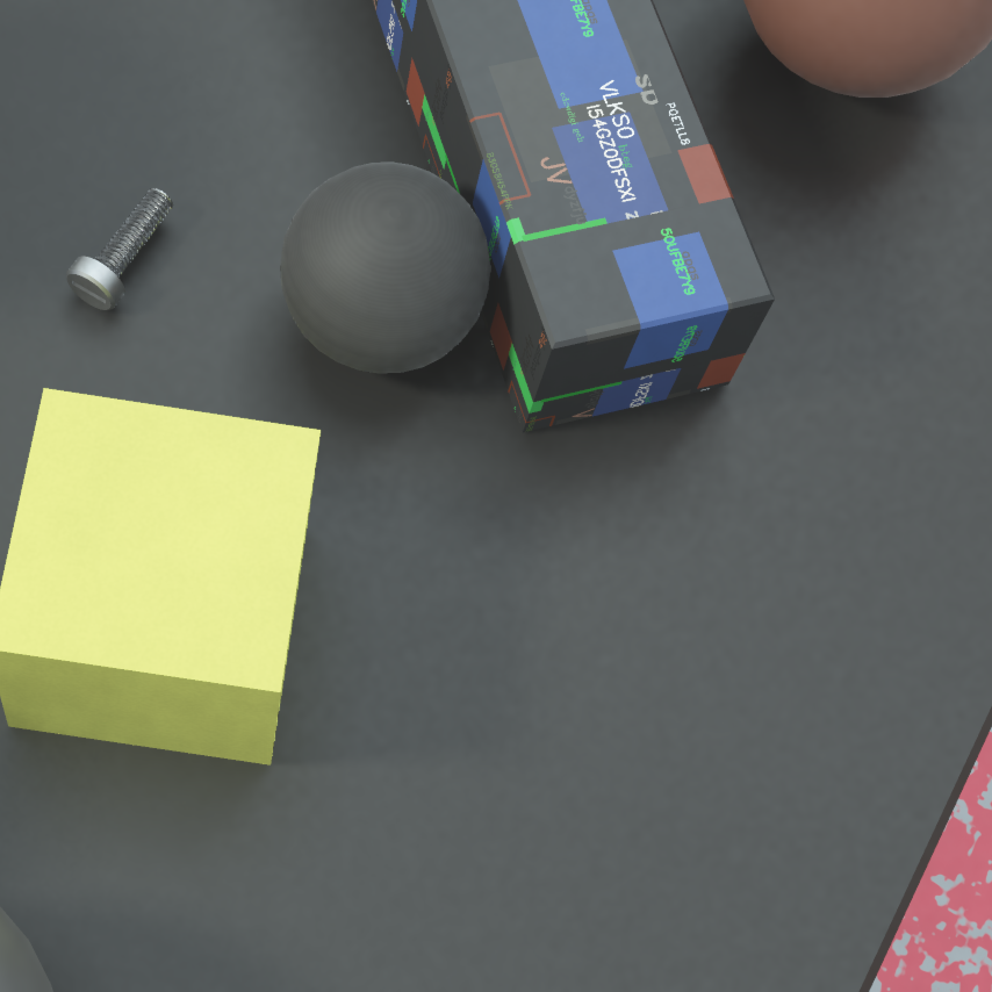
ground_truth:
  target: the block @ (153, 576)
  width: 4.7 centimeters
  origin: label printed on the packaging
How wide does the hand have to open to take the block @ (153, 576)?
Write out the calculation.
Actual size ≈ 4.7 cm (as stated)
So the width is 4.7 cm.
